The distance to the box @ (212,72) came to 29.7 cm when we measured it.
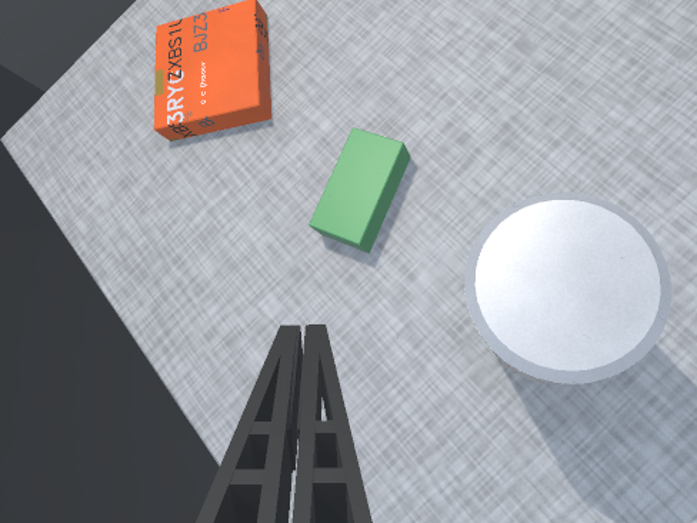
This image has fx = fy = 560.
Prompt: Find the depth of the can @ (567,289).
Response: about 14.9 cm

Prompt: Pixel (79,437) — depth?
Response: about 99 cm

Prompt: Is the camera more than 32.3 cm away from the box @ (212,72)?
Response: no

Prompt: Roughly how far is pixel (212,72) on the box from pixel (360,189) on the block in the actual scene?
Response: about 11.3 cm

